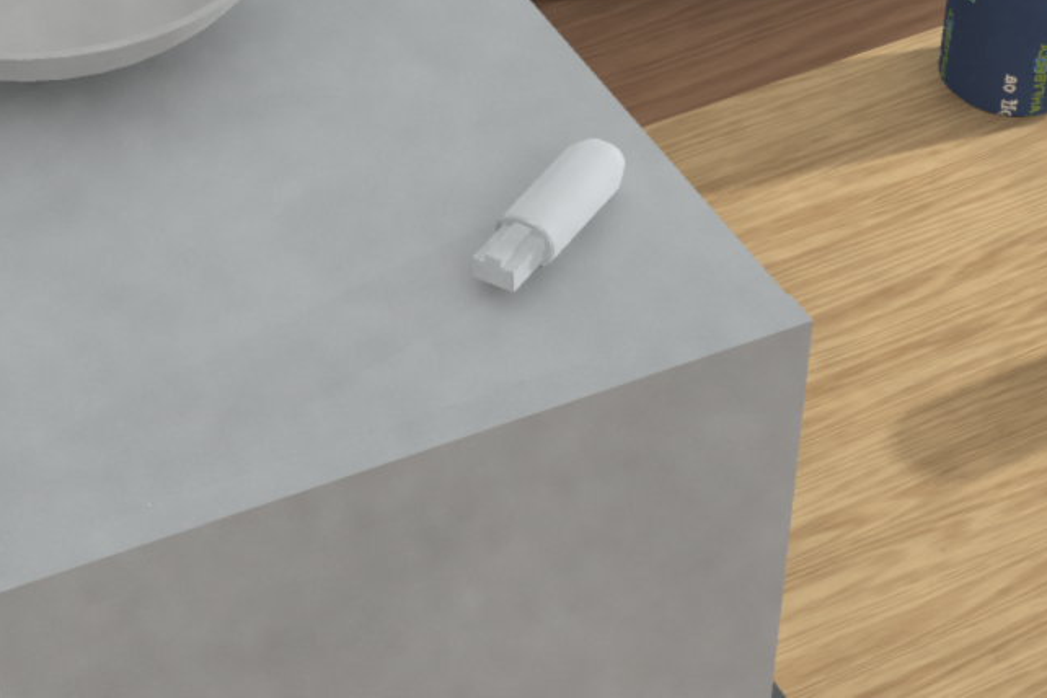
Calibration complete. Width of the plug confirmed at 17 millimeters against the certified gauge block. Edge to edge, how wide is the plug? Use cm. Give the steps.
True size = 1.7 cm, as given
No estimate is needed, so the answer is 1.7 cm.
